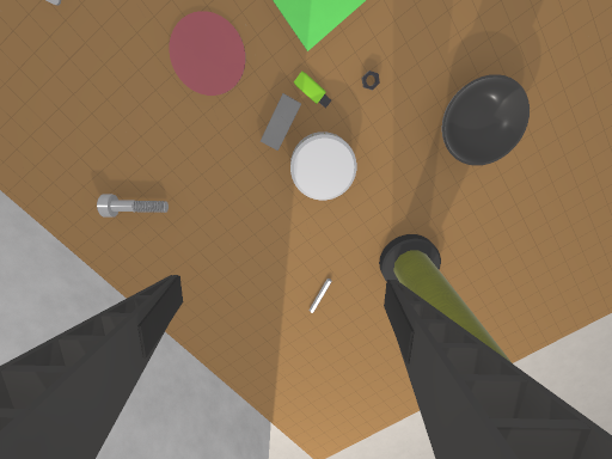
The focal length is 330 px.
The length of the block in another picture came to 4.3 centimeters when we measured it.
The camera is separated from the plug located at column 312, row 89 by 40.7 centimeters.
